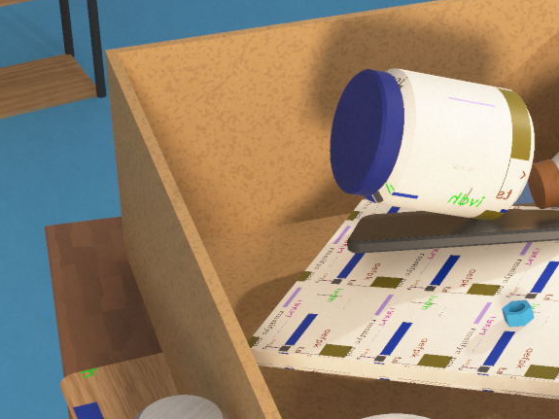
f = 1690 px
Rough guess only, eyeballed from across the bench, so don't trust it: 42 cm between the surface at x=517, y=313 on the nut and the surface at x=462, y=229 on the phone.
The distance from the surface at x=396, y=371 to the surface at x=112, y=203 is 162.8 cm.
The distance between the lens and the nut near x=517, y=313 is 100.4 cm.
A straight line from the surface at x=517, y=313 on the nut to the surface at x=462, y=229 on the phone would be 9.6 cm long.
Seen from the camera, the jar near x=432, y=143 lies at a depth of 103.3 cm.
